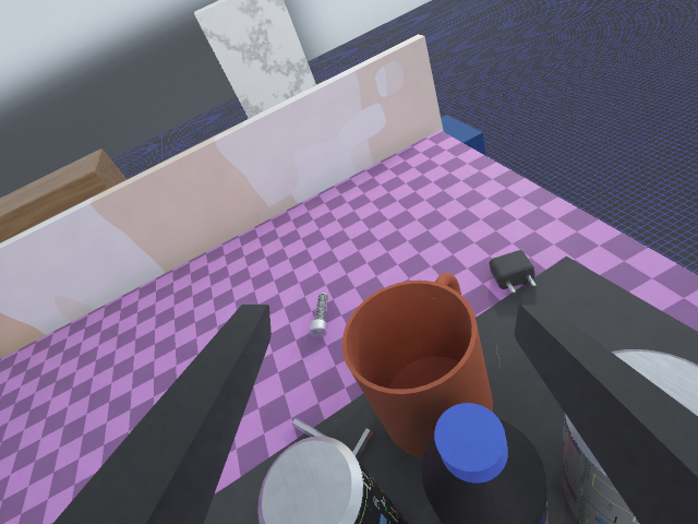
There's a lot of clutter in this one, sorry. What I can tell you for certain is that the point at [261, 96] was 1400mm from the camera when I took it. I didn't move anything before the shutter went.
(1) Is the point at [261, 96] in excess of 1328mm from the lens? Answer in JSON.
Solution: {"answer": true}
